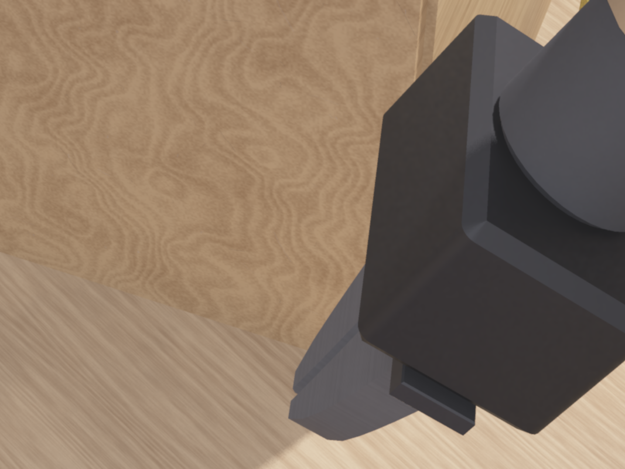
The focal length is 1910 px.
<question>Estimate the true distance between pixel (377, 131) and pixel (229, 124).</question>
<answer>Roughly 5.9cm.</answer>
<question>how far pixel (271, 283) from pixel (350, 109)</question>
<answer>Around 12.1cm, point to point.</answer>
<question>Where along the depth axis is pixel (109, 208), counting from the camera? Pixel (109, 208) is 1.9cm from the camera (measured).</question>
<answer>It looks closer to 75.6cm, so I'd double-check that 1.9cm.</answer>
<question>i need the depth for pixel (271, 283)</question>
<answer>Depth: 75.6cm.</answer>
